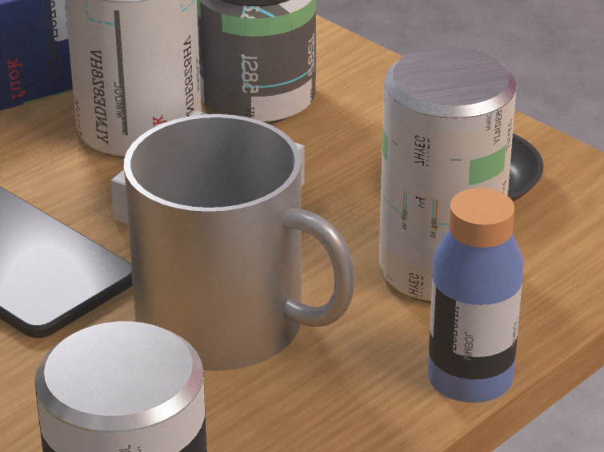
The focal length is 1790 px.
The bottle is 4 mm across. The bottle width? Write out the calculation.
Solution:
4 mm can't be right, so I'll go by the picture.
Depth ~ 85.4 cm
Edge pixels: (432, 292), (520, 298)
Size in pixels = sqrt((520 - 432)**2 + (298 - 292)**2) = 88 px
True size = depth * size in pixels / focal length = 85.4 * 88 / 1790 = 4.2 cm
